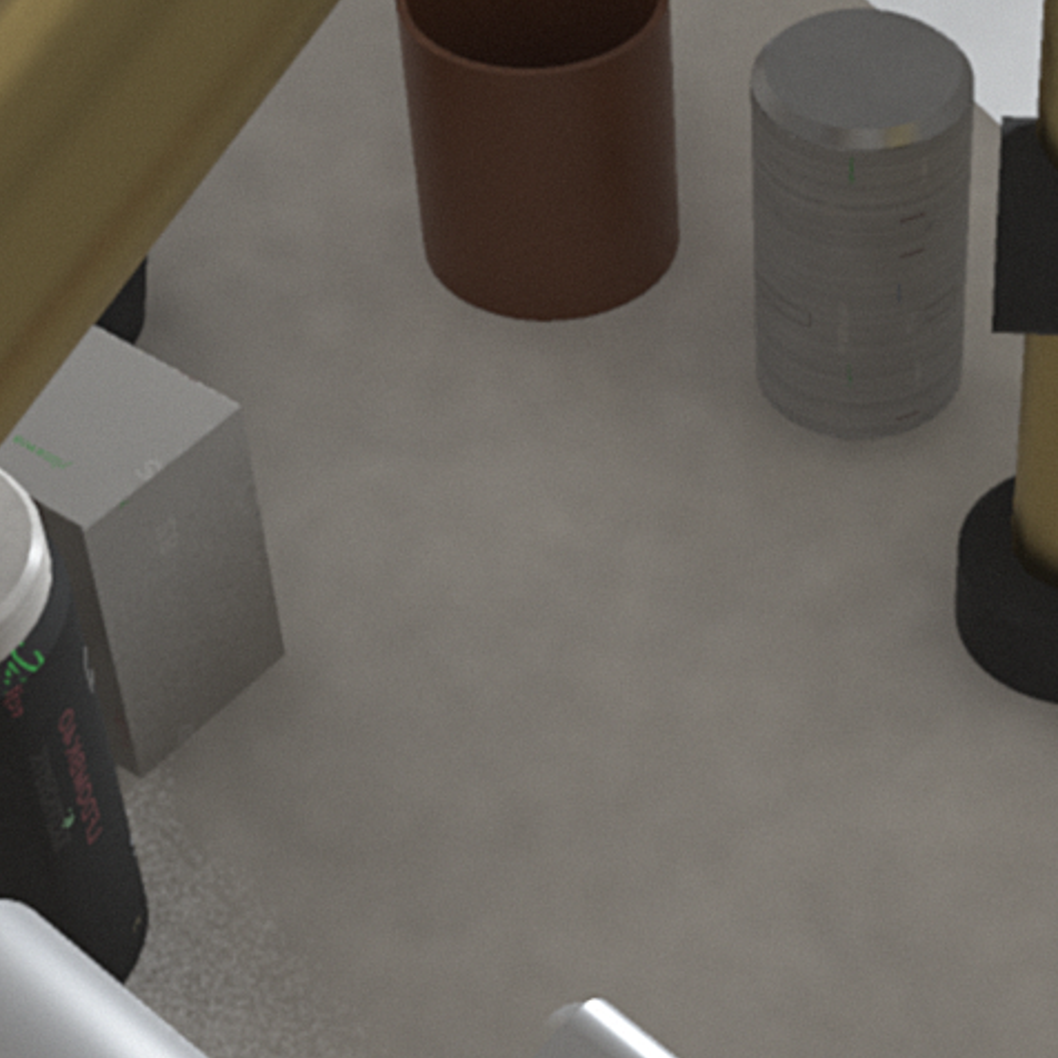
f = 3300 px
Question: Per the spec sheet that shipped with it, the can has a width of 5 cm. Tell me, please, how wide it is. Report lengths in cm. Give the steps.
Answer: Actual size = 5.0 cm (from the question)
Answer: 5.0 cm
